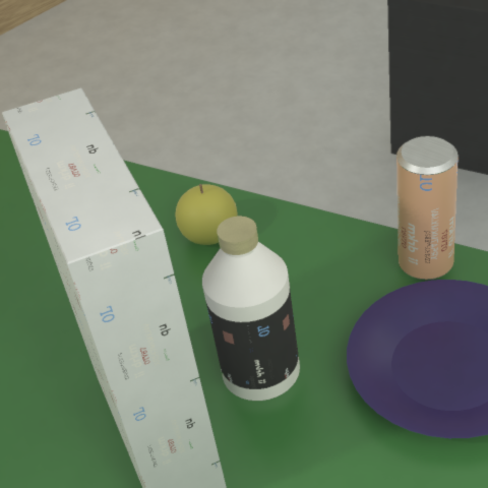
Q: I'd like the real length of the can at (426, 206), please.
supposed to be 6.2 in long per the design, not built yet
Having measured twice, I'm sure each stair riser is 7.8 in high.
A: Around 5.4 in.
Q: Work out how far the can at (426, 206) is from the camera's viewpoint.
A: Around 32 in.
